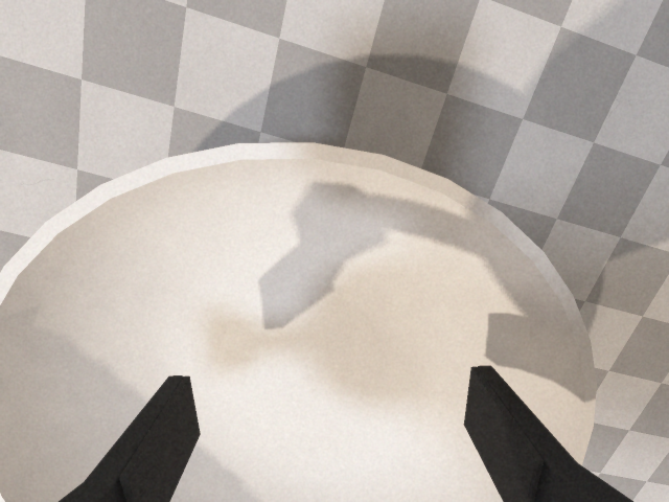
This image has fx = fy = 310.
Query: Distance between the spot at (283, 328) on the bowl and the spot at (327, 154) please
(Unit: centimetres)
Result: That's roughly 7.5cm.
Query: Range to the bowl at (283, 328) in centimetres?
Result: Looks like 11.6cm.
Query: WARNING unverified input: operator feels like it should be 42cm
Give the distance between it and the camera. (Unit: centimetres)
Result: About 11.6cm from the camera.
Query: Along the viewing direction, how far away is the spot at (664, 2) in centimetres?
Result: Close to 9.4cm.
